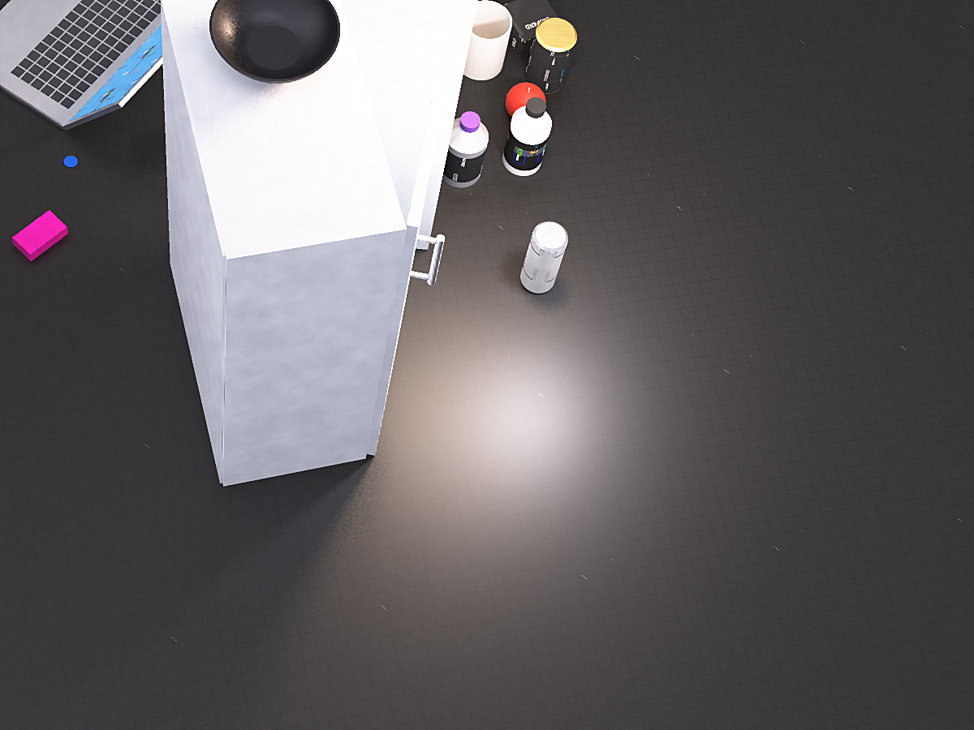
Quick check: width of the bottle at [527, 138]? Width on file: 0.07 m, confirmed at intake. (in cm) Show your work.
Physical span = 7.0 cm (as stated)
Answer: 7.0 cm
